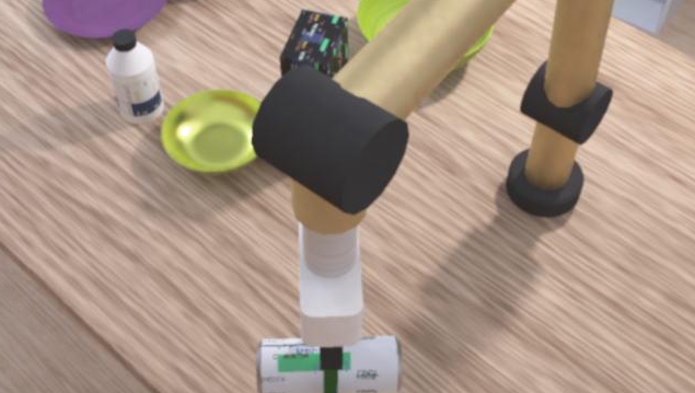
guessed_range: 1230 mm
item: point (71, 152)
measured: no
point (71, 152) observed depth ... 1226 mm.
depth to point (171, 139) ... 1213 mm.
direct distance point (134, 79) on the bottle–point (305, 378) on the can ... 540 mm.
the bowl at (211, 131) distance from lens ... 1243 mm.
